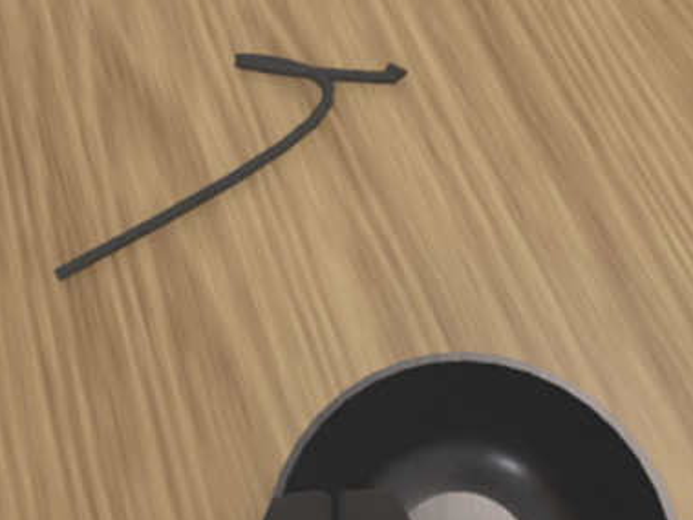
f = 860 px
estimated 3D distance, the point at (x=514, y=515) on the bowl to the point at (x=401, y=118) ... 18.4 centimeters.
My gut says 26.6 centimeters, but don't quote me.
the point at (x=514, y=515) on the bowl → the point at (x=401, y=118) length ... 18.4 centimeters.
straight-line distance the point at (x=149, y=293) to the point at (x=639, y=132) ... 23.1 centimeters.
